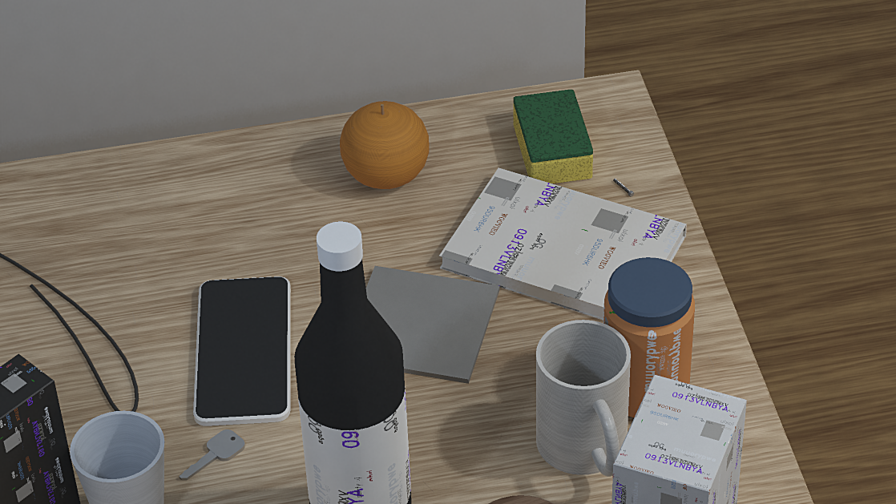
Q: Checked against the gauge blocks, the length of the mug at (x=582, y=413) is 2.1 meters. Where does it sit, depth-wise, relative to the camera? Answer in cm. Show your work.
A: 2.1 meters can't be right, so I'll go by the picture.
Actual size ≈ 11.9 cm
Edges: (578, 473), (584, 319)
Size in the image = √((584 - 578)² + (473 - 319)²) = 154 px
Focal length ≈ 2270 px
Distance = focal length · actual size / size in the image = 2270 · 11.9 / 154 = 175.4 cm
